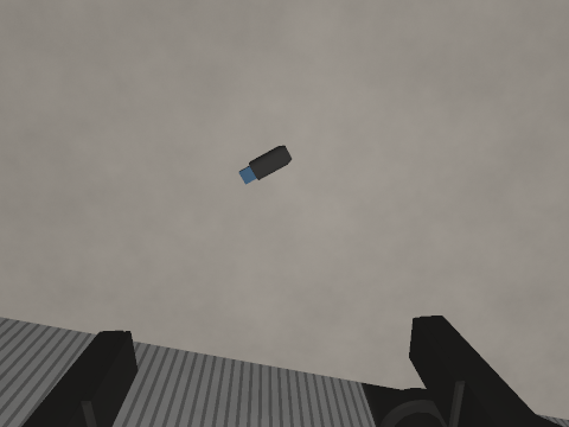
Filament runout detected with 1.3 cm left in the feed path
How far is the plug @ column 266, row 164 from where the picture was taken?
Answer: 30.5 cm.
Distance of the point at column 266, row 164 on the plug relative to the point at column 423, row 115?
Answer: 15.3 cm.
